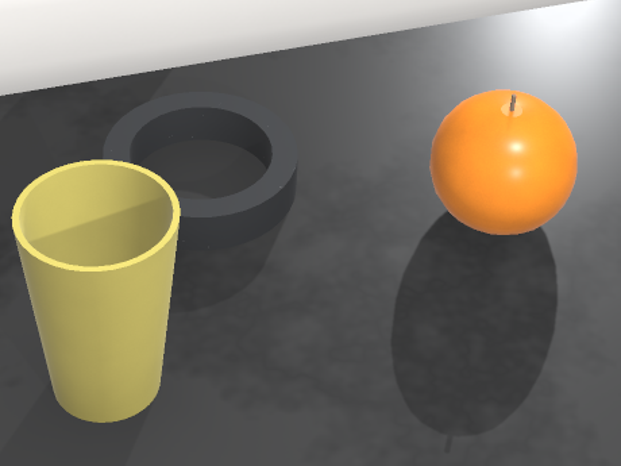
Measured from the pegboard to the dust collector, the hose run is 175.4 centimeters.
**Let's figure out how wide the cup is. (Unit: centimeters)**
roughly 6.2 cm

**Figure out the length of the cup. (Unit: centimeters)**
roughly 12.3 cm

